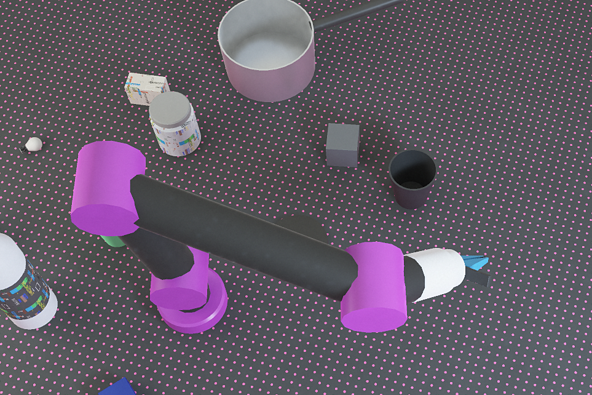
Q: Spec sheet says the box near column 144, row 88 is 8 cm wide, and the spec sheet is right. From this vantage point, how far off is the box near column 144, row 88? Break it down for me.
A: Real span ≈ 8.0 cm (as stated)
Endpoints: (124, 87), (164, 92)
Span in the image = √((164 − 124)² + (92 − 87)²) = 40 px
Focal length ≈ 890 px
Distance = focal length × real span / span in the image = 890 × 8.0 / 40 = 178.0 cm
